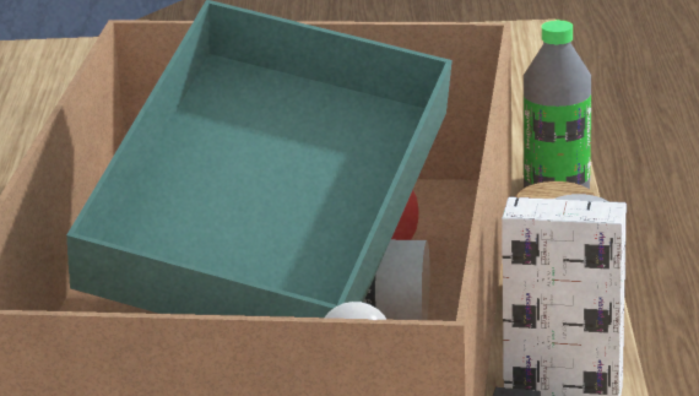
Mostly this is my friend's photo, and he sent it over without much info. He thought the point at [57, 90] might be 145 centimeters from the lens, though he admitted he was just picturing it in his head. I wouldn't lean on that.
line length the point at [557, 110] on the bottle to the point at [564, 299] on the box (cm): 38
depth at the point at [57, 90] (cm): 239
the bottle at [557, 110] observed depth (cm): 203
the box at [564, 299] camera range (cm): 169
